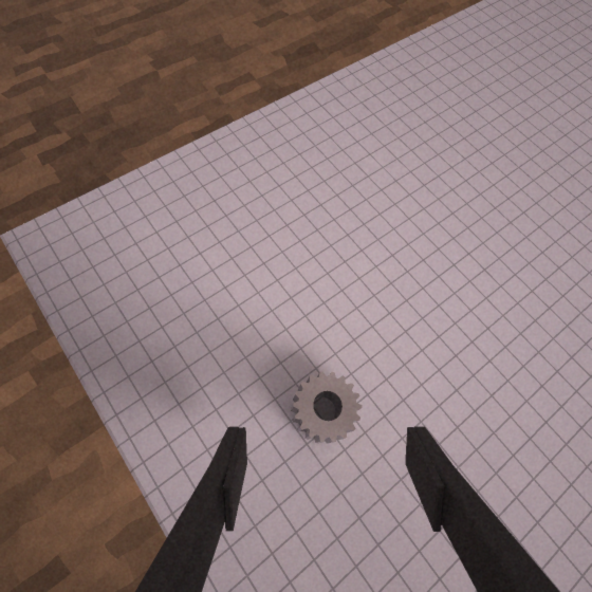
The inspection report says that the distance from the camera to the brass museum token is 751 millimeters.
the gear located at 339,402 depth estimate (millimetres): 172
